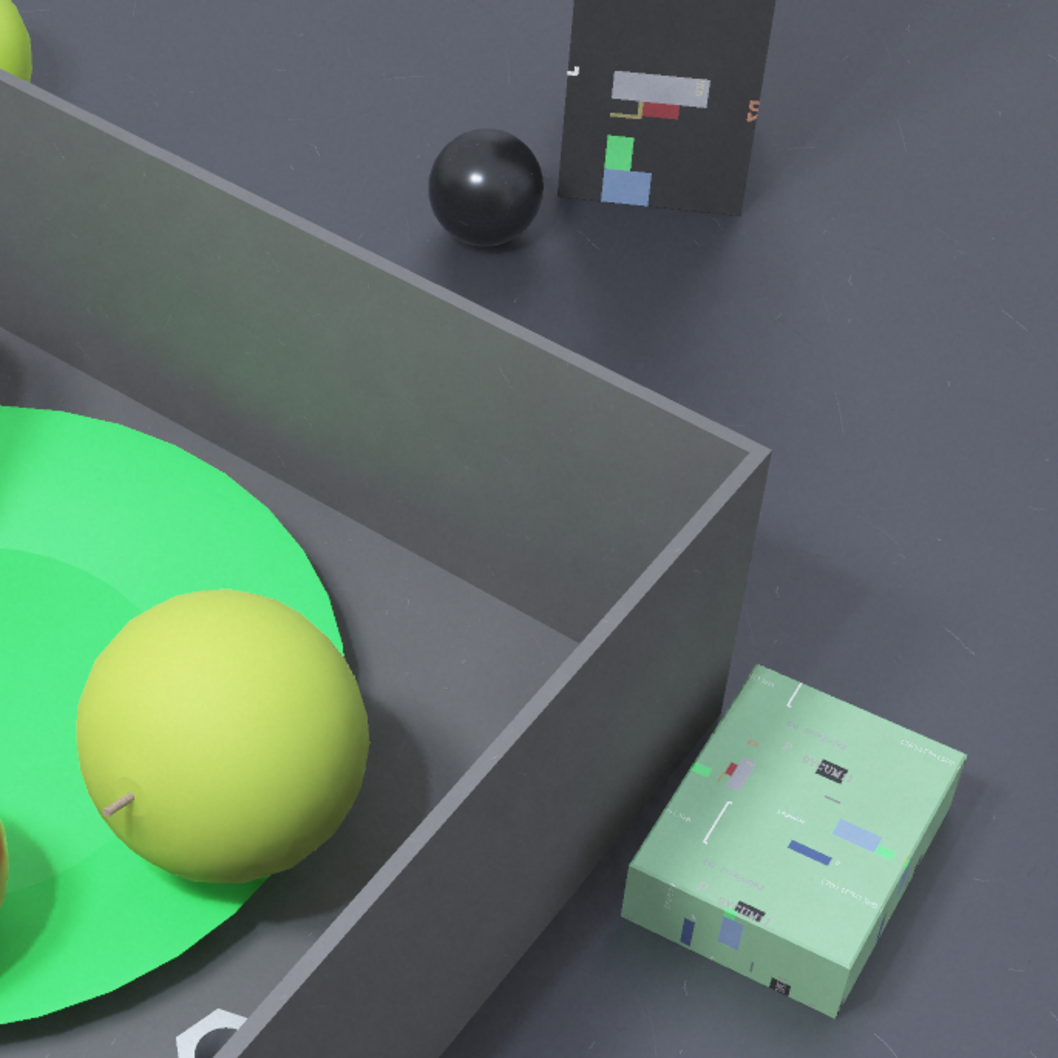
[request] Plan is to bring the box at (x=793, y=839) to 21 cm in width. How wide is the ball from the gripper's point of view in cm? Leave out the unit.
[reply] 4.2
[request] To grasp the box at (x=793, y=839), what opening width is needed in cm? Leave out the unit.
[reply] 7.2
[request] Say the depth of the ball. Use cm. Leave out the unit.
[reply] 88.1
